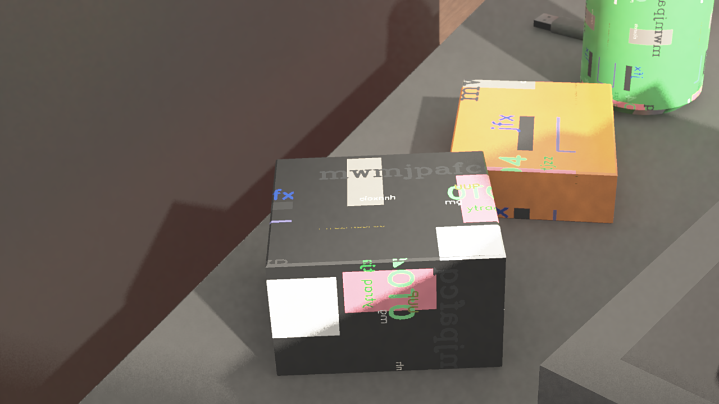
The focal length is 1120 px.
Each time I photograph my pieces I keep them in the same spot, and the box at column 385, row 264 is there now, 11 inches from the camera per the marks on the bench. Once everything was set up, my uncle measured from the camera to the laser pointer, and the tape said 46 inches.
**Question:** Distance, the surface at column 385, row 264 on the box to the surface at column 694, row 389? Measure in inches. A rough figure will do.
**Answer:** 4 inches.

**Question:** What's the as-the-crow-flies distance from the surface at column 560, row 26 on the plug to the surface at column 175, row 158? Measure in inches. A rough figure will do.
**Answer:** 7 inches.

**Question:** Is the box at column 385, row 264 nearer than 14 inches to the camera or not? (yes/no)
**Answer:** Yes.

